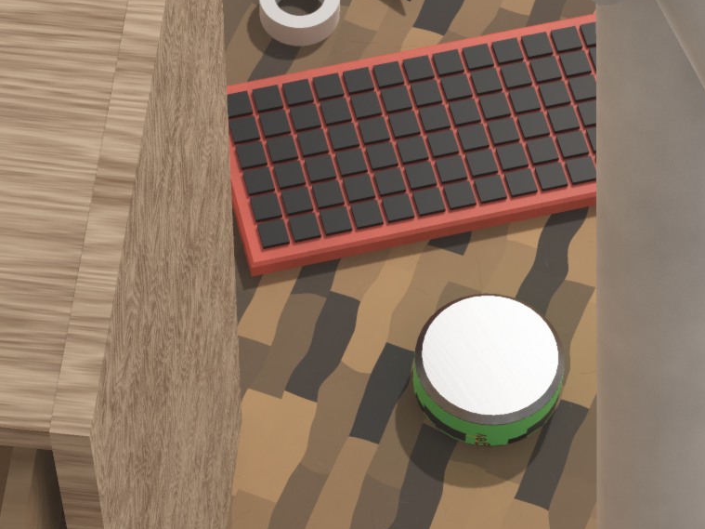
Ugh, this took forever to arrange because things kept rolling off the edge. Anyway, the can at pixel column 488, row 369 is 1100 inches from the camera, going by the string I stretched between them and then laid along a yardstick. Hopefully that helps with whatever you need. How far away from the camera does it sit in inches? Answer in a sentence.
I think there's been a mix-up: it looks like 56.3 inches, not 1100 inches.

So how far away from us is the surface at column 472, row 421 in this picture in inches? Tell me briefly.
Somewhere near 55.7 inches.

